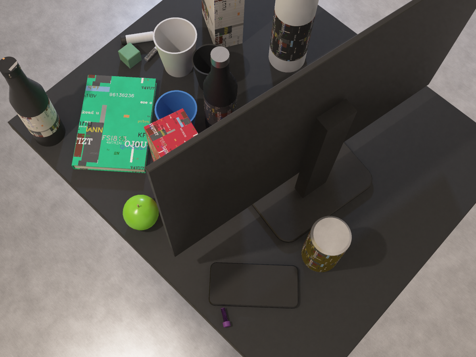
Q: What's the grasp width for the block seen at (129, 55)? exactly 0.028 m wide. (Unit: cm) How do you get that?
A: True size ≈ 2.8 cm (as stated)
No estimate is needed, so the answer is 2.8 cm.
